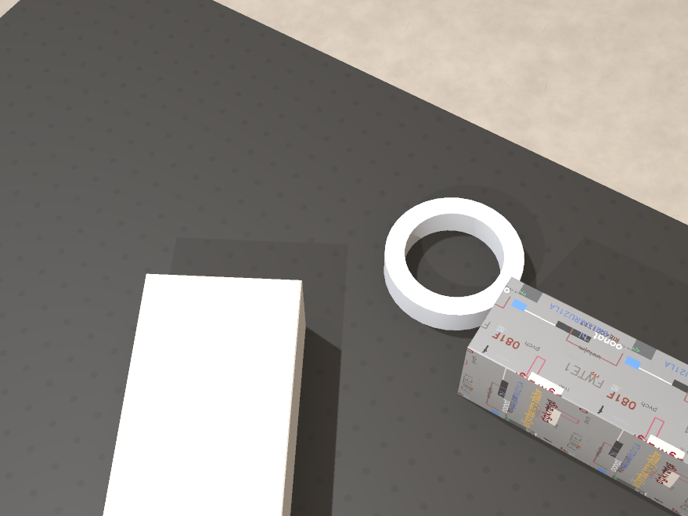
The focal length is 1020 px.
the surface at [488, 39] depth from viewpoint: 203.5 cm.
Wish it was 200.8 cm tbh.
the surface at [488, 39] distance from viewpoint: 203.5 cm.
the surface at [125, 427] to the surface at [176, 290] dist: 10.6 cm.
